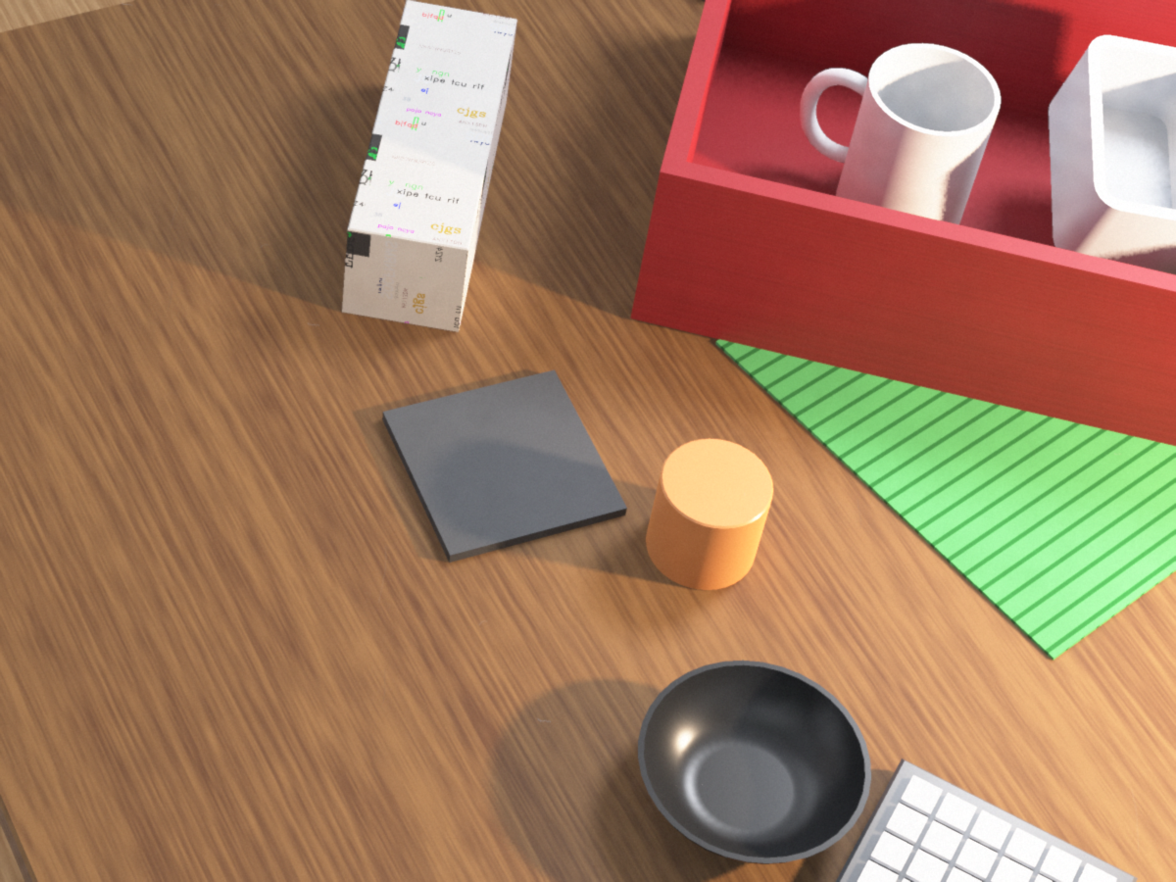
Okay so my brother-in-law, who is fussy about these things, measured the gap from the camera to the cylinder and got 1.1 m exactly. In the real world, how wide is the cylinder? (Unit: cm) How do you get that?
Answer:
Depth = 110.0 cm (from the question)
Opposite edges: (654, 500), (763, 528)
Apparent size = sqrt((763 - 654)^2 + (528 - 500)^2) = 113 px
Focal length ≈ 2470 px
Actual size = depth * apparent size / focal length = 110.0 * 113 / 2470 = 5.0 cm
